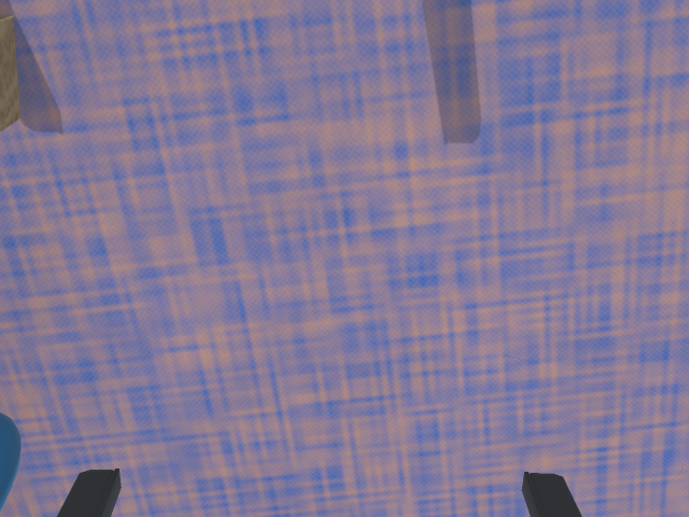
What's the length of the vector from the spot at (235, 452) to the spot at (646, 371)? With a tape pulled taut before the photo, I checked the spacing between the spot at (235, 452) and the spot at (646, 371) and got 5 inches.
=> 5 inches
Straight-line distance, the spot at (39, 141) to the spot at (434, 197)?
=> 4.1 inches
